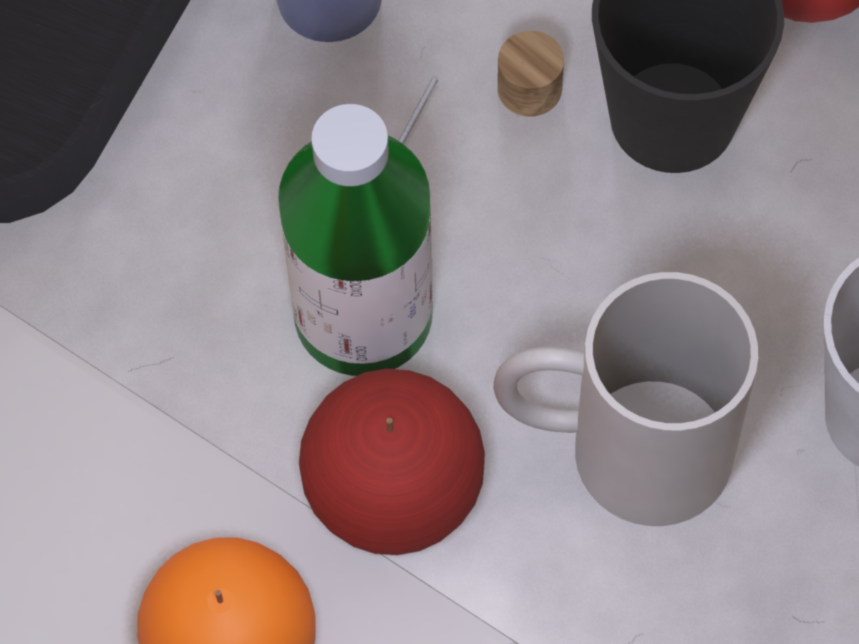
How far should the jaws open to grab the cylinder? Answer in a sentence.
The width of the cylinder is 3 cm.

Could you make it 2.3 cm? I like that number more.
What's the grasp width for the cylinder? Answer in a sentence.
Width-wise, the cylinder comes in at 3 cm.

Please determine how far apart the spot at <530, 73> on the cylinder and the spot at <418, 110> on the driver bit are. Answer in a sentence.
The distance from the spot at <530, 73> on the cylinder to the spot at <418, 110> on the driver bit is 5.7 cm.

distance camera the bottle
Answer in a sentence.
The distance between the lens and the bottle is 112.9 cm.

